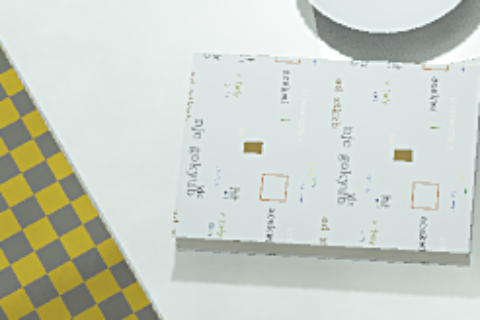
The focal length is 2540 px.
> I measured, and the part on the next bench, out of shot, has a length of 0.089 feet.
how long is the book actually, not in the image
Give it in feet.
0.7 feet
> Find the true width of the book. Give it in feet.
0.5 feet
